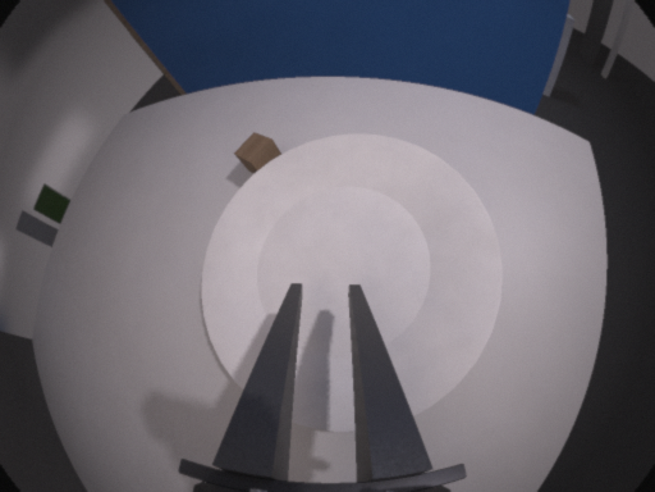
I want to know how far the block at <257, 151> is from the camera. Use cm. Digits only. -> 21.2
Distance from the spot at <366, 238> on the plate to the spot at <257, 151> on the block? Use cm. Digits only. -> 13
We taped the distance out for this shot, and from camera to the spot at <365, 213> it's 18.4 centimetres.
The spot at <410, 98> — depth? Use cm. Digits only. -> 22.3
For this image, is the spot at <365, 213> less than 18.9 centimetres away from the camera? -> yes
